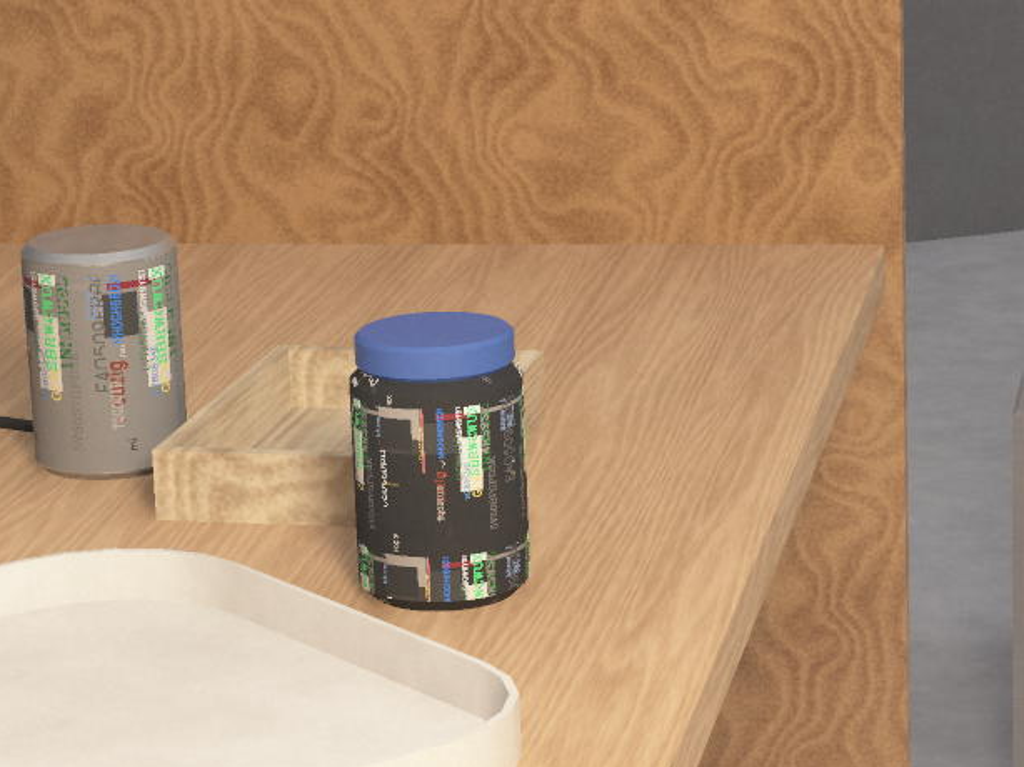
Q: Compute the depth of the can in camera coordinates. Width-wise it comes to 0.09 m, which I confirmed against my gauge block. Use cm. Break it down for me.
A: Actual size ≈ 9.0 cm, as given
Edge pixels: (29, 357), (180, 347)
Size in the image = √((180 - 29)² + (357 - 347)²) = 151 px
Focal length ≈ 4040 px
Depth = focal length × actual size / size in the image = 4040 × 9.0 / 151 = 240.8 cm
